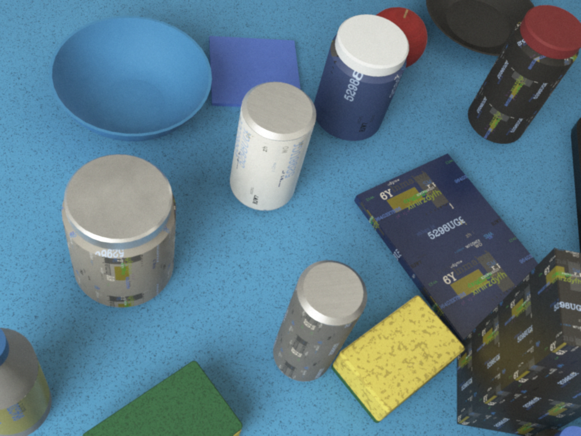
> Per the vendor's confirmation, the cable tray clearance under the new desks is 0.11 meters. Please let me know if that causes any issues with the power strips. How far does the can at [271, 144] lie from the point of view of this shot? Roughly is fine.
0.61 meters
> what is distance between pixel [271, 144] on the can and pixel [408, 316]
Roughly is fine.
0.19 meters
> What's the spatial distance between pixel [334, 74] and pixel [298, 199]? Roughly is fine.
0.13 meters
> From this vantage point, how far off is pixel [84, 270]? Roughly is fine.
0.58 meters
